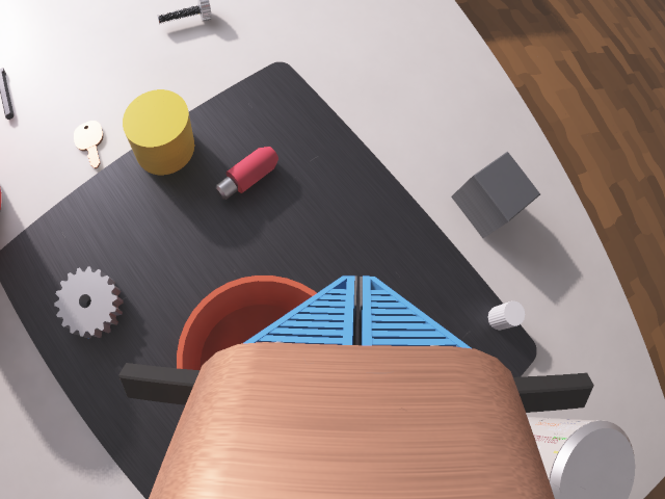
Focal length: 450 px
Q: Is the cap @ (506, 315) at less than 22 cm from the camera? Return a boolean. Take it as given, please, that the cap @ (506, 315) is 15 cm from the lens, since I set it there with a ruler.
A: True.
